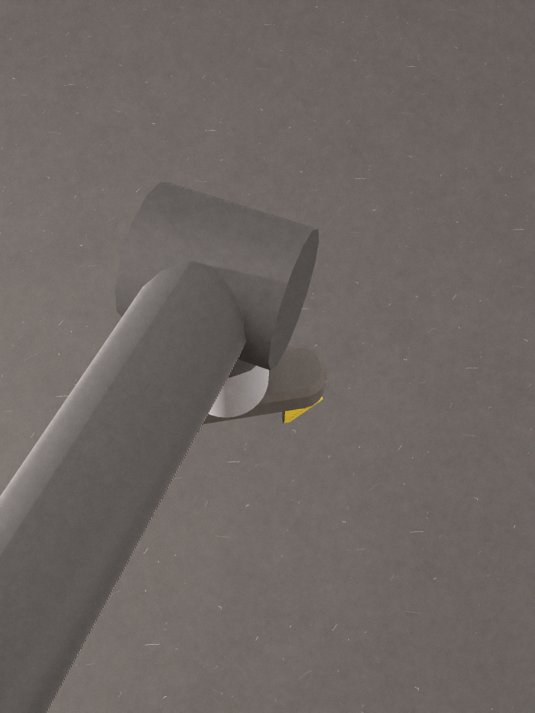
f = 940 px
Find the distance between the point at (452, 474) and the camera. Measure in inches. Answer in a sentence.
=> The point at (452, 474) sits about 37.8 in away.
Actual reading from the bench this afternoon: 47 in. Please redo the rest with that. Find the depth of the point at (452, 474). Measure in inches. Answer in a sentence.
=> The stated value is 47 in.
